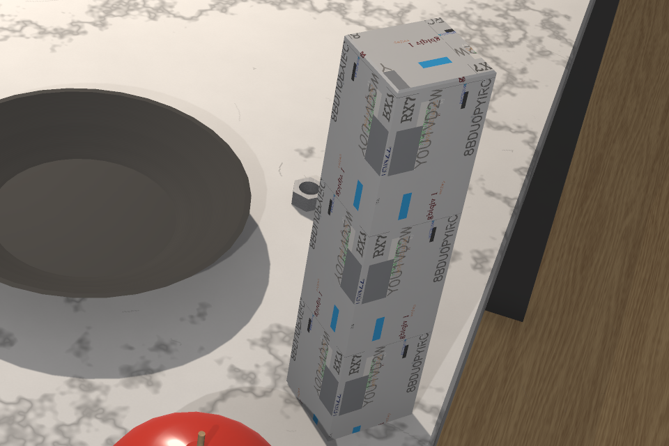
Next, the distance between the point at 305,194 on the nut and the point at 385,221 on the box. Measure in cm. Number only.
19.4

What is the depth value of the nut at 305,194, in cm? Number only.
76.3

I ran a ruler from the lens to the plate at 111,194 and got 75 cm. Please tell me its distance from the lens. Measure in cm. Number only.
75

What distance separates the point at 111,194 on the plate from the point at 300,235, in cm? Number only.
9.6

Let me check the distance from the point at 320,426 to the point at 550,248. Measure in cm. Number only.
118.8

